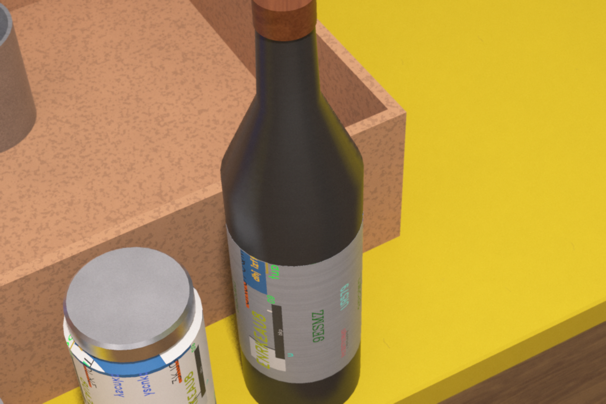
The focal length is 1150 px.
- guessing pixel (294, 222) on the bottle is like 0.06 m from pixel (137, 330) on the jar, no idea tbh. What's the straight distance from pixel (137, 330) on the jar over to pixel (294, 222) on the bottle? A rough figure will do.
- 0.1 m
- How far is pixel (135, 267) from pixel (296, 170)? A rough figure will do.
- 0.12 m
